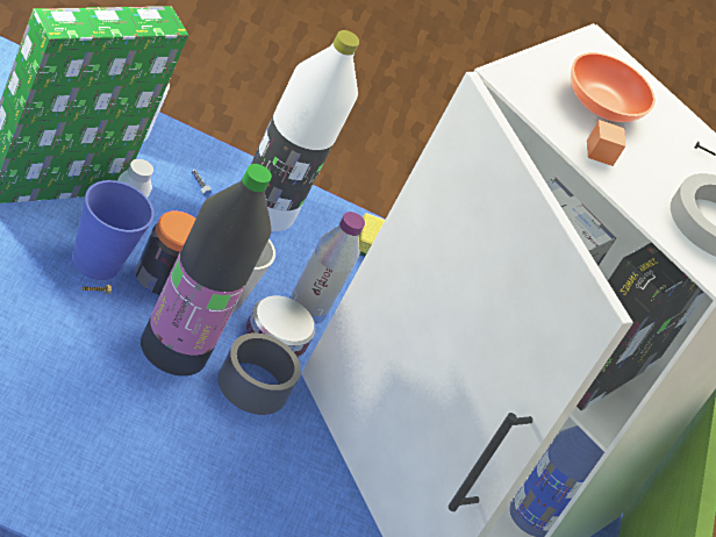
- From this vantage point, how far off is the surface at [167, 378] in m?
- 2.6 m.
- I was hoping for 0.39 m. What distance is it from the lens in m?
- 2.6 m.
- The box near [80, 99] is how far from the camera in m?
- 2.62 m.
